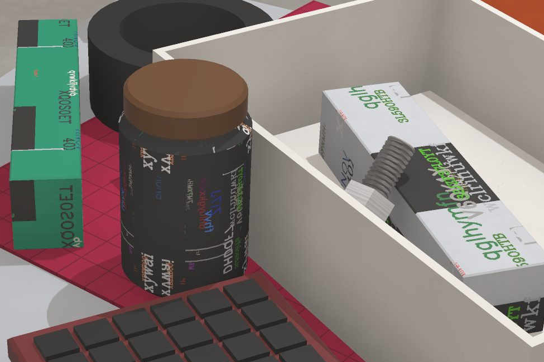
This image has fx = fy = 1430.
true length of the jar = 11 centimetres
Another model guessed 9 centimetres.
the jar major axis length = 11 centimetres
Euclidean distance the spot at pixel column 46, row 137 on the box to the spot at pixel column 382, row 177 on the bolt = 18 centimetres
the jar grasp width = 6 centimetres
